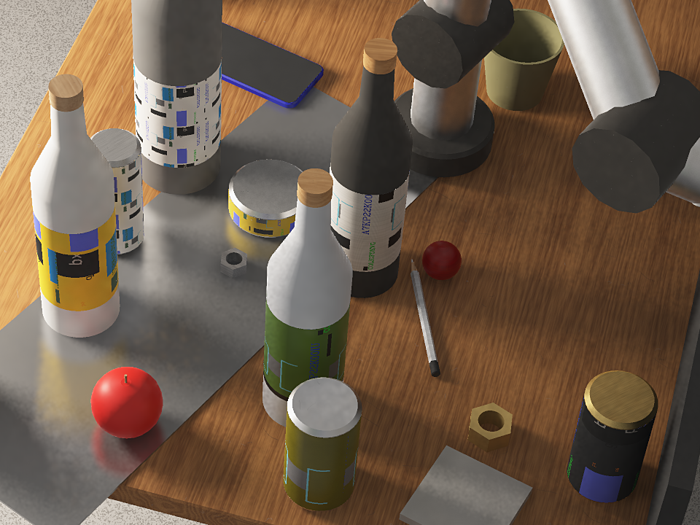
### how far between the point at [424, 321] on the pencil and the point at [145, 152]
0.34m

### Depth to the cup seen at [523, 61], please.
2.22m

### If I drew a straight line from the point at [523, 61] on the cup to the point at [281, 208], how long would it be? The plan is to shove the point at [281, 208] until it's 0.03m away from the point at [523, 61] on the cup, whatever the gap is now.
0.37m

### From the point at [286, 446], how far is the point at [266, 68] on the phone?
0.56m

